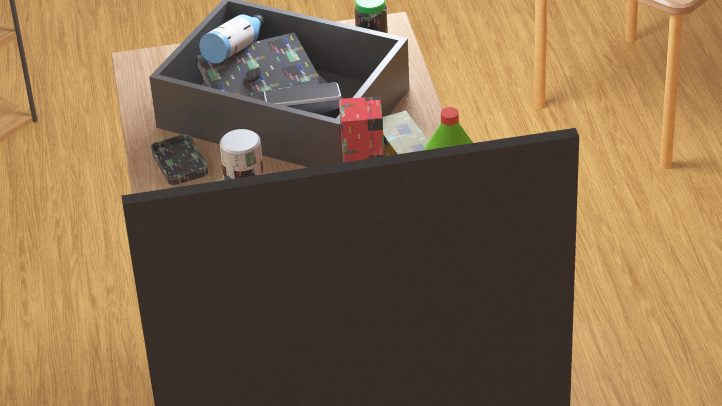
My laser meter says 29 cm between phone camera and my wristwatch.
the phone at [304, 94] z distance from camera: 356 cm
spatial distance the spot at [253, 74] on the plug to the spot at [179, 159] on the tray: 22 cm
